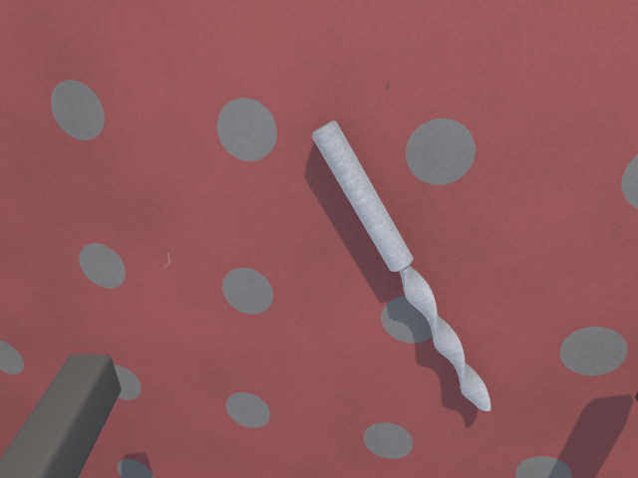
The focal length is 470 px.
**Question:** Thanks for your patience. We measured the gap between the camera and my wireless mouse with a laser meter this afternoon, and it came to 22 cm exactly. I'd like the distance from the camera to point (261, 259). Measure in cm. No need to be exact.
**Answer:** around 11 cm

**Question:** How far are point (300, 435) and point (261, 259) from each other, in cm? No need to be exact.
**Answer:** around 6 cm

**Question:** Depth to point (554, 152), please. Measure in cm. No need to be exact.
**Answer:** around 9 cm

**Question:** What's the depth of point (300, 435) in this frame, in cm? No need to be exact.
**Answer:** around 13 cm

